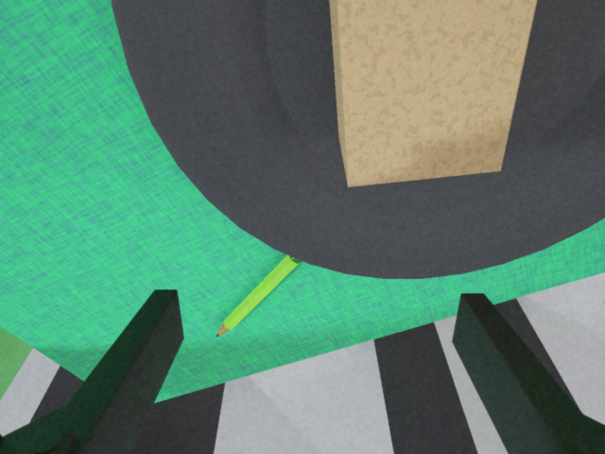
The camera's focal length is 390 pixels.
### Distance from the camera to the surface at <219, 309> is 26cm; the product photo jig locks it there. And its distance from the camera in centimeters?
The camera is 26cm from the surface at <219, 309>.

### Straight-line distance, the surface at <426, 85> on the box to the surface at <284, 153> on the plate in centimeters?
Straight line: 7.7cm.

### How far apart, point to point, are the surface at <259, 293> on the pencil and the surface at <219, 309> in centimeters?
3.9cm

